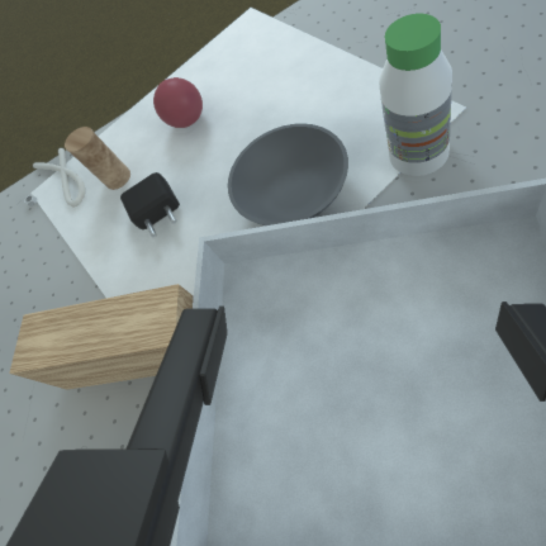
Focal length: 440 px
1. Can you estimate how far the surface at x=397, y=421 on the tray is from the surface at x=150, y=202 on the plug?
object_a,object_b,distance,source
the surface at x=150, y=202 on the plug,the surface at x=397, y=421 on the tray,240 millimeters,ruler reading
240 millimeters
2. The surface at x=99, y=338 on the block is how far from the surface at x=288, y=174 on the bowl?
178 millimeters
